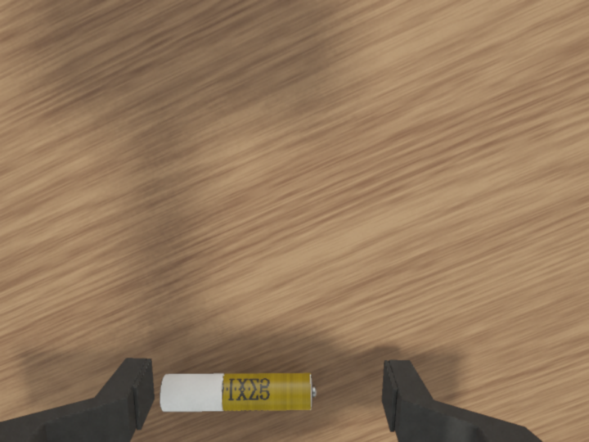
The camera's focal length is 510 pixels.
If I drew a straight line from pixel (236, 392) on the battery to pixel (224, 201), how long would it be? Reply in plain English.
approx 5.5 centimetres
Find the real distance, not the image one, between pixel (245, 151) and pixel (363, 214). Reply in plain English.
About 3.7 centimetres, straight-line.
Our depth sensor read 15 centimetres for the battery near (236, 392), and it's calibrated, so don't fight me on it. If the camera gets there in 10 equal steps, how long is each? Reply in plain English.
Going by the figure you gave, it's 1.5 centimetres.
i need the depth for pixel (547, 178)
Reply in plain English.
It's 14.2 centimetres away.
